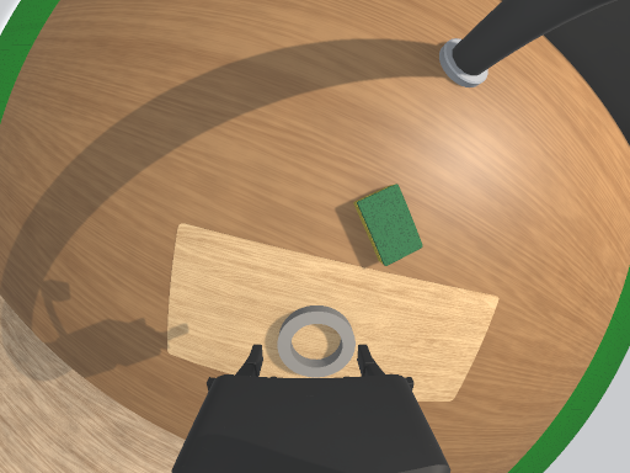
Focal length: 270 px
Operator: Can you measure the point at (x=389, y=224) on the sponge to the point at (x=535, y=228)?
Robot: I'd say 12.6in.
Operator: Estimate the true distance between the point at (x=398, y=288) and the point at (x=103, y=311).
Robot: Just about 20.5in.
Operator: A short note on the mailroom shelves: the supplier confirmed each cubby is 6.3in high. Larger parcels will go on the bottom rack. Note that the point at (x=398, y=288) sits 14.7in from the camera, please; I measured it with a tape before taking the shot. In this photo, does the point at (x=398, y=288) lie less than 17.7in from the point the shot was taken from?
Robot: Yes.
